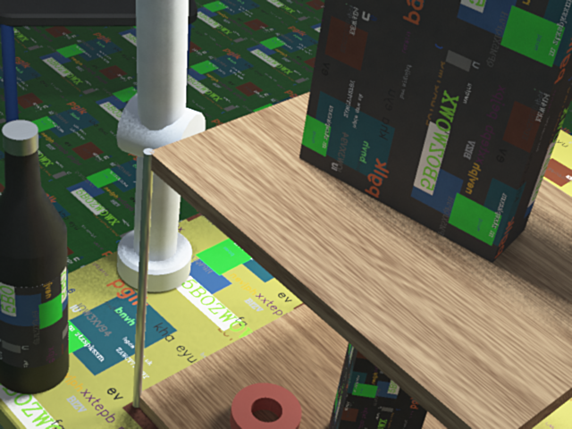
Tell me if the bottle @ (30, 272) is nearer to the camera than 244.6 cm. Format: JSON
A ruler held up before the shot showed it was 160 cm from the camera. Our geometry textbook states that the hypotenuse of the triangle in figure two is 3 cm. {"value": true}
